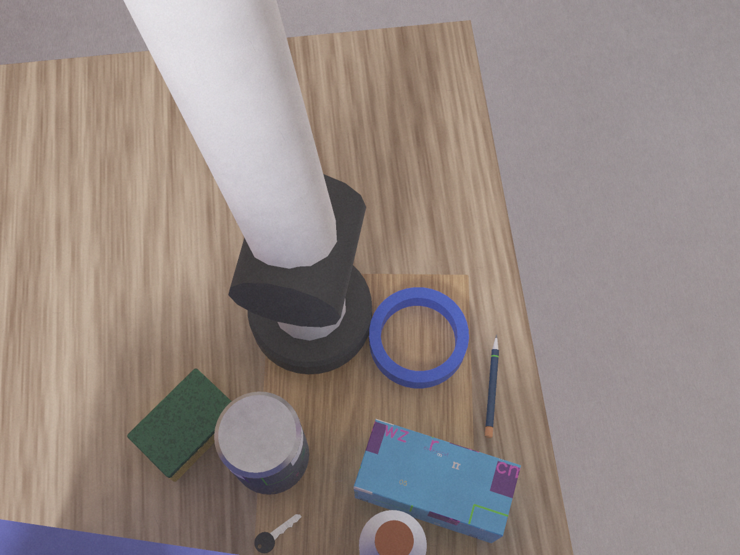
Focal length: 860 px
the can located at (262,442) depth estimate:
28.6 in
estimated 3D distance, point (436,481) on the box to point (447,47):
20.3 in
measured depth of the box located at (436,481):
29.5 in
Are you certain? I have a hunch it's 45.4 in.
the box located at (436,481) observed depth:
29.5 in
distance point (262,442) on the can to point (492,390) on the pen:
9.7 in
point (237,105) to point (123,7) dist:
65.3 in
